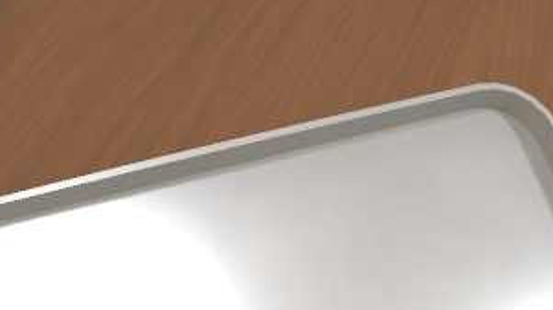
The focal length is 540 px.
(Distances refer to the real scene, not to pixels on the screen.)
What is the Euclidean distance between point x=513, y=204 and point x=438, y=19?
Roughly 11.3 cm
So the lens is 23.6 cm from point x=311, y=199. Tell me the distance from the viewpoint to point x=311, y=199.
23.6 cm
